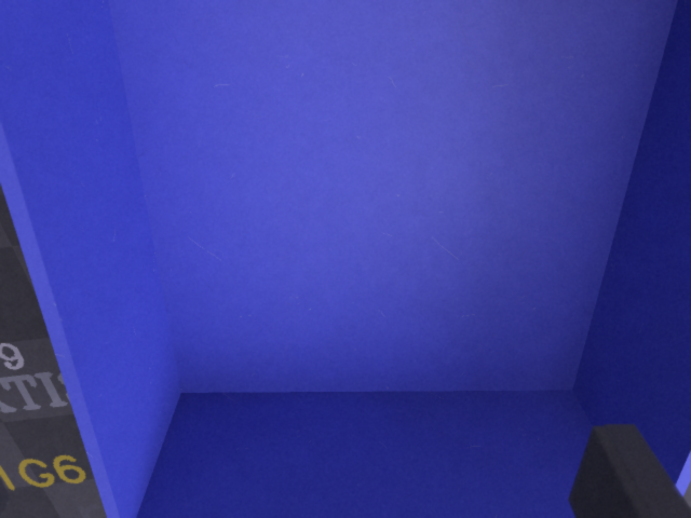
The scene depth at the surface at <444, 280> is 24.9 cm.
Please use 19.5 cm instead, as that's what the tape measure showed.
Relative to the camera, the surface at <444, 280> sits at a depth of 19.5 cm.
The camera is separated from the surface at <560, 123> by 16.8 cm.
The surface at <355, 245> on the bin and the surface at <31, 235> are 10.1 cm apart.
